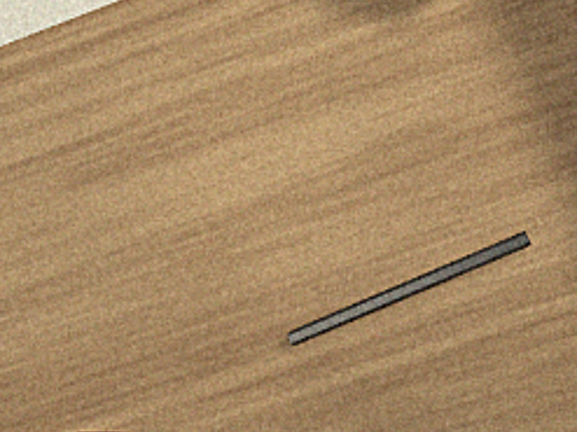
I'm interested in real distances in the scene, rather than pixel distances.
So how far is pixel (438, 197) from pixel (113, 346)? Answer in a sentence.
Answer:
The straight-line distance between pixel (438, 197) and pixel (113, 346) is 3.7 inches.
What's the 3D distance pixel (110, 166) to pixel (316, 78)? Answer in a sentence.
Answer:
The direct distance between pixel (110, 166) and pixel (316, 78) works out to 2.4 inches.
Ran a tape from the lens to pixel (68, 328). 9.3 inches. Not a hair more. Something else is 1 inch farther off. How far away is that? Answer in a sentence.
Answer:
That comes to 10.3 inches.
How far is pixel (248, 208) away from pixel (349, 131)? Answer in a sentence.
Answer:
Measured in 3D, the distance from pixel (248, 208) to pixel (349, 131) is 1.3 inches.
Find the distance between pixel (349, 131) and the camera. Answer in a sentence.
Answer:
Seen from the camera, pixel (349, 131) lies at a depth of 8.5 inches.
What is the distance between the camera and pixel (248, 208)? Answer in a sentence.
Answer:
Relative to the camera, pixel (248, 208) sits at a depth of 8.8 inches.
